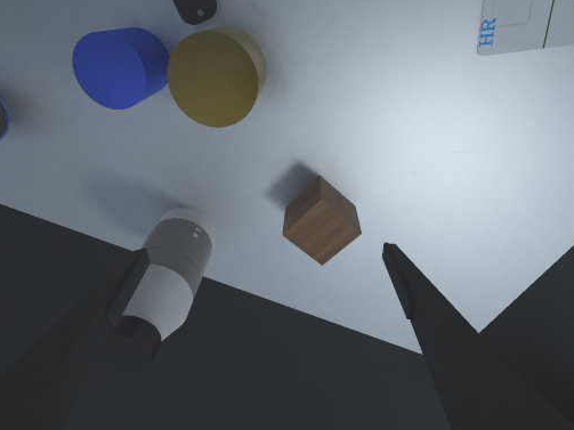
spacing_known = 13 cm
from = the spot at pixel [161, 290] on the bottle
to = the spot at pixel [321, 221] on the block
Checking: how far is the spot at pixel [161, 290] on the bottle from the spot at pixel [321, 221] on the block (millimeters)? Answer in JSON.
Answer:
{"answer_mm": 130}
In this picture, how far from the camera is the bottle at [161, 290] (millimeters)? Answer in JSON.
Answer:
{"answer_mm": 251}
